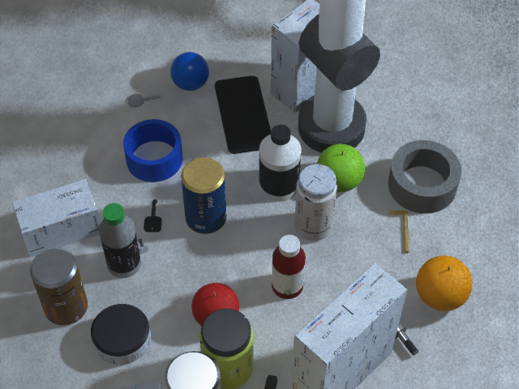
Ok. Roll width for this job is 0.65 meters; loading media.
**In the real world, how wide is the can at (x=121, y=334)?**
approx. 0.08 meters

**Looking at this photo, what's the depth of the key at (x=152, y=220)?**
approx. 1.6 meters

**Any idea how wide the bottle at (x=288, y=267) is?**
approx. 0.05 meters

